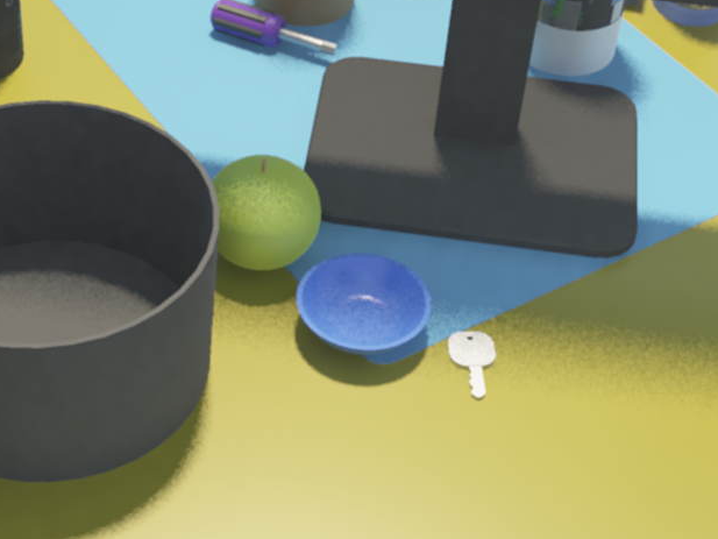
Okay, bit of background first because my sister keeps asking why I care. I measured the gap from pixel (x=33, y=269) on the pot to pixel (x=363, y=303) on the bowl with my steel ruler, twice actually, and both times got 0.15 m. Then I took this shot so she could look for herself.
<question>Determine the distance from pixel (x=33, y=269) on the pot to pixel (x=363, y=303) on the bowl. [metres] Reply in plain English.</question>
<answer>0.15 m</answer>
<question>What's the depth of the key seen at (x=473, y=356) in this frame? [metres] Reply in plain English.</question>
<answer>It's 0.759 m away.</answer>
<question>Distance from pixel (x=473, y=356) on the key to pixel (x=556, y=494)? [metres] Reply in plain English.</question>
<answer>Straight line: 0.077 m.</answer>
